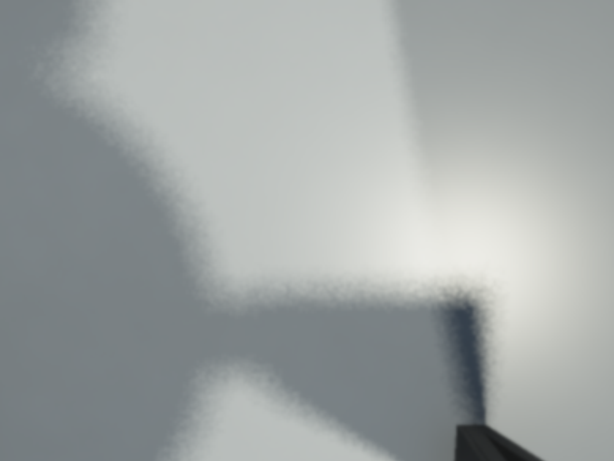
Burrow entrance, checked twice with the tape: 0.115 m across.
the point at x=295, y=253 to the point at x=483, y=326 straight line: 0.028 m.
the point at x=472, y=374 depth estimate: 0.095 m.
